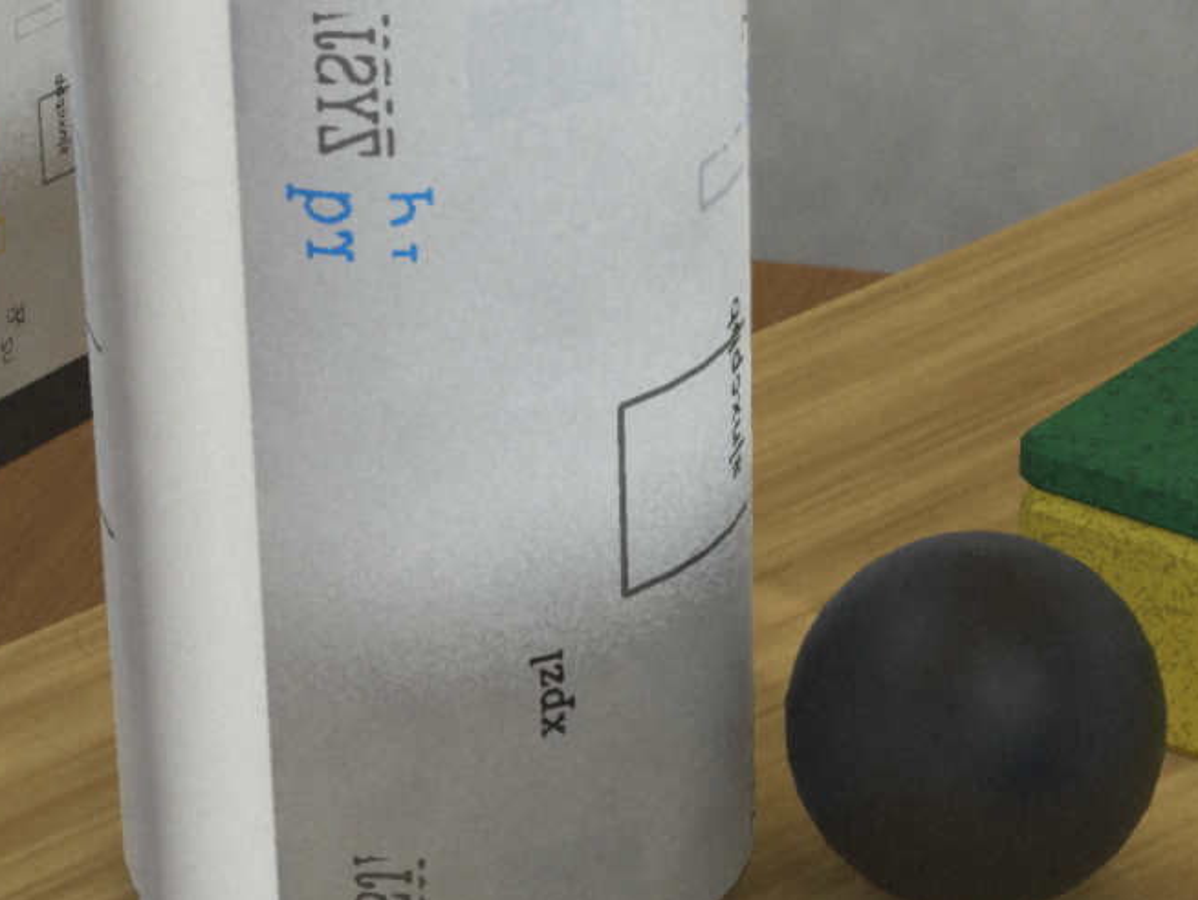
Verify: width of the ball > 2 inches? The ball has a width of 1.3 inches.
nope
